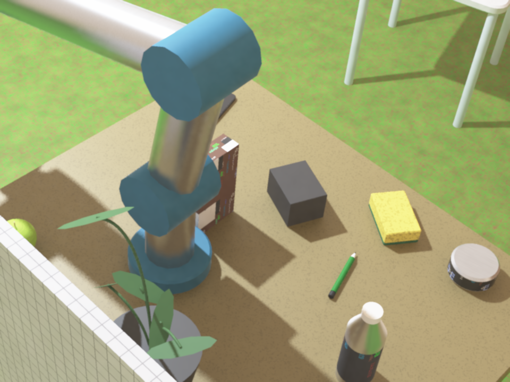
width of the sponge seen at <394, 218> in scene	0.07 m.
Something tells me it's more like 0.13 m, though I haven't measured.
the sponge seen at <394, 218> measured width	0.07 m.
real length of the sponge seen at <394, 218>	0.1 m.
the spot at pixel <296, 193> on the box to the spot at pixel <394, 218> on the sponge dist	0.18 m.
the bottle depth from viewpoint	1.29 m.
